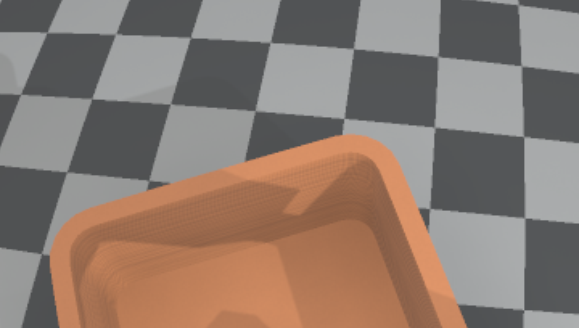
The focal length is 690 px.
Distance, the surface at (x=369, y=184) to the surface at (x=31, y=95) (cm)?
12.5

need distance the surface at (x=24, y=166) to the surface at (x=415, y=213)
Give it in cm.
12.9

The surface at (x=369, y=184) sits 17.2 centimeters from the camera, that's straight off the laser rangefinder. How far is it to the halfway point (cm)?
8.6

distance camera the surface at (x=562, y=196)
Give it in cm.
19.6

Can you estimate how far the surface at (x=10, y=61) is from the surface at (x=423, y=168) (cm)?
15.2

